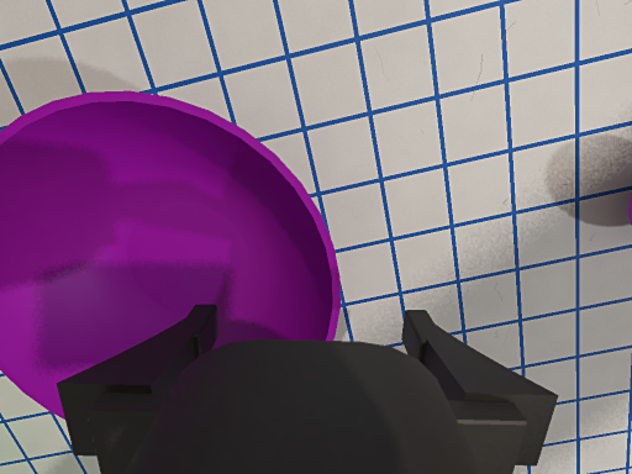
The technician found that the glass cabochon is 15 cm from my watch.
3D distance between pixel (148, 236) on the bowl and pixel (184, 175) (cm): 3.6
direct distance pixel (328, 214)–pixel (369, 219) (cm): 2
